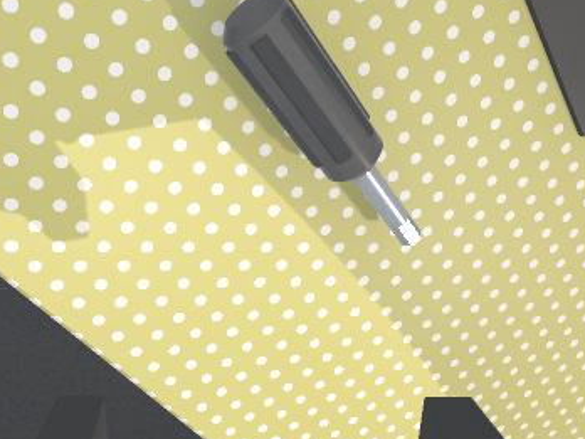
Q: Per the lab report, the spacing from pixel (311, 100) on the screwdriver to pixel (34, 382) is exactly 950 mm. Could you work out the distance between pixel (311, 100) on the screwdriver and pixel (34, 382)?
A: 950 mm.
